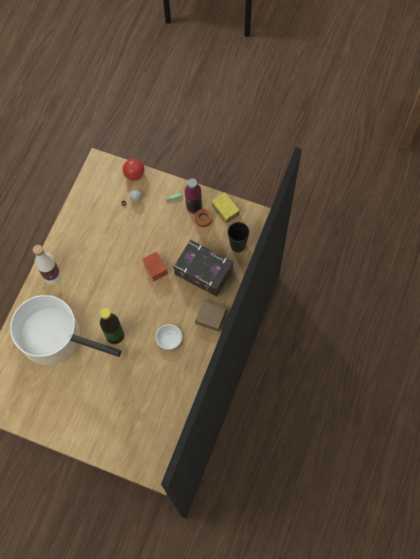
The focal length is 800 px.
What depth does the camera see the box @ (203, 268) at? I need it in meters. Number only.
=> 2.6
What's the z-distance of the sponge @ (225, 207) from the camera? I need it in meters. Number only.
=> 2.72
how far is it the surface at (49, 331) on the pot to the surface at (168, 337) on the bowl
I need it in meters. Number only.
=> 0.39
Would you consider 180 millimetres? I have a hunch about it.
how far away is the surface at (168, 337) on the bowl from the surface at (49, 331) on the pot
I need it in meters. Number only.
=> 0.39
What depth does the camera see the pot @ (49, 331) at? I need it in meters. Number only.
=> 2.61
